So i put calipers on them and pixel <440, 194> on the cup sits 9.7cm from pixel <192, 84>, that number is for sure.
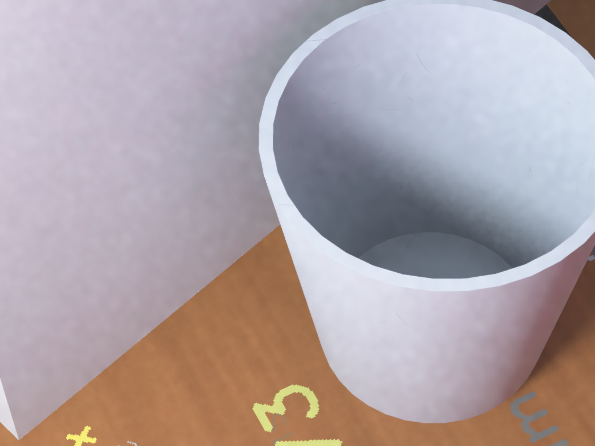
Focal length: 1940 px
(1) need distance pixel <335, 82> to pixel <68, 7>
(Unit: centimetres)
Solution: 10cm.
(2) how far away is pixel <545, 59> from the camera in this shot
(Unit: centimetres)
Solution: 49.9cm.
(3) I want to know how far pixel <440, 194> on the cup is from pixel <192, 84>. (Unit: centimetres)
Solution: 9.7cm.
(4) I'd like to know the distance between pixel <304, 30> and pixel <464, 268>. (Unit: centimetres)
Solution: 9cm.
